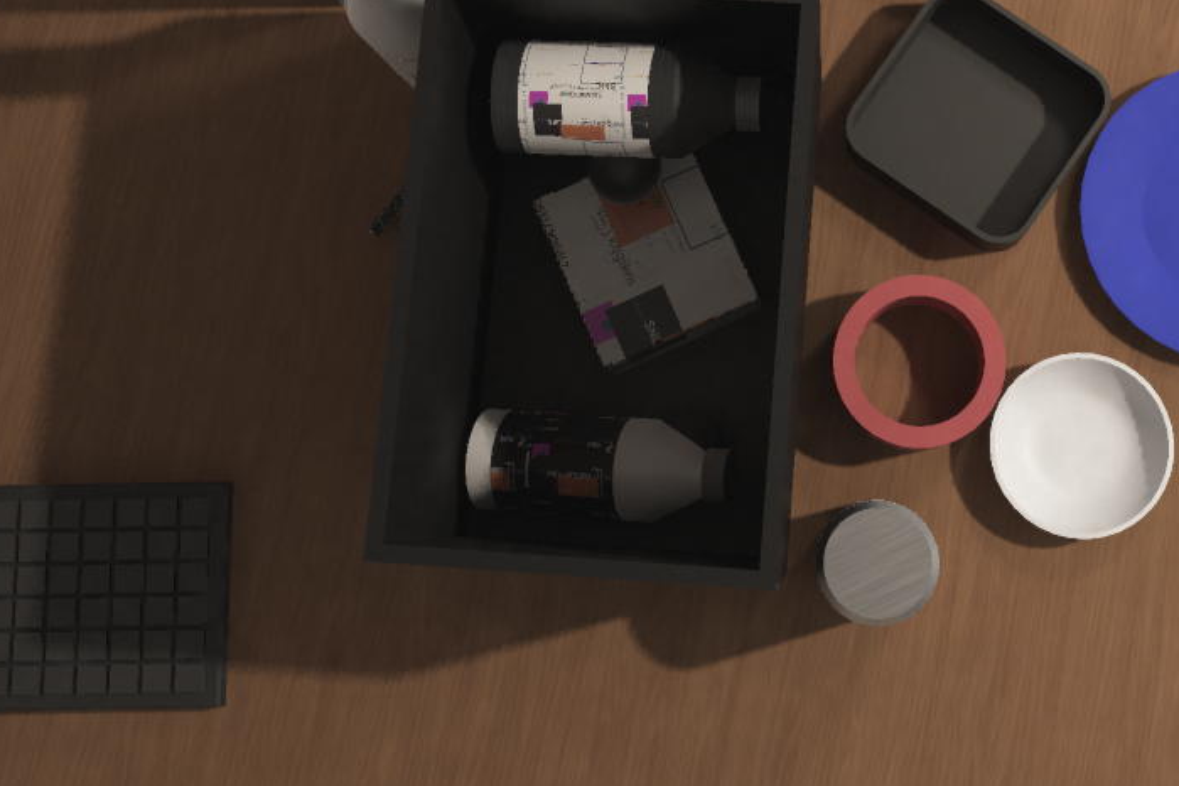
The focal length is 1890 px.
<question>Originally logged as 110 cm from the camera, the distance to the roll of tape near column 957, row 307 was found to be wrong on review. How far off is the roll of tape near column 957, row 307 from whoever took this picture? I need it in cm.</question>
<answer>110.4</answer>
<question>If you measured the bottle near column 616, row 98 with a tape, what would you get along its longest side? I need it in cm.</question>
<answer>14.8</answer>
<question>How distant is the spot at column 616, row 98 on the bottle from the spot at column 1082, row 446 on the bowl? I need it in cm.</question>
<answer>35.6</answer>
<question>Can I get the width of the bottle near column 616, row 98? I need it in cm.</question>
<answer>6.1</answer>
